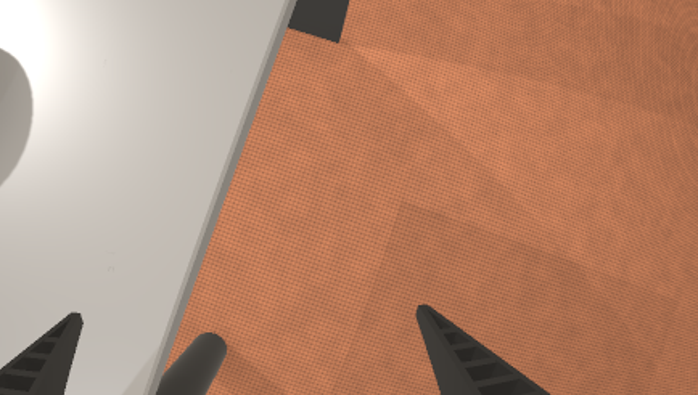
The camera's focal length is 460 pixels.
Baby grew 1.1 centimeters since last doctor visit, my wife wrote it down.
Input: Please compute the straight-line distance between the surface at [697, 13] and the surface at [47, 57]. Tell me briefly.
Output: Looks like 208.9 centimeters.
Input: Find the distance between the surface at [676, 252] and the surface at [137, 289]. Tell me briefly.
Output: Just about 163 centimeters.
